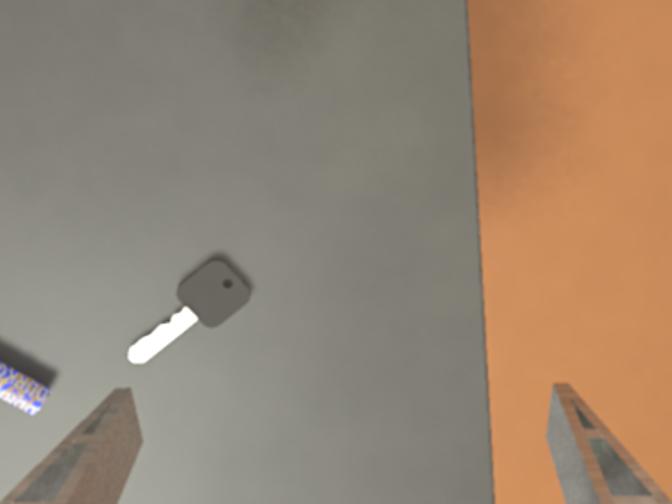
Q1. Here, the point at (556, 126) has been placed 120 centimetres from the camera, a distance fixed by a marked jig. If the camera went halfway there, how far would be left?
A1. 60 centimetres.

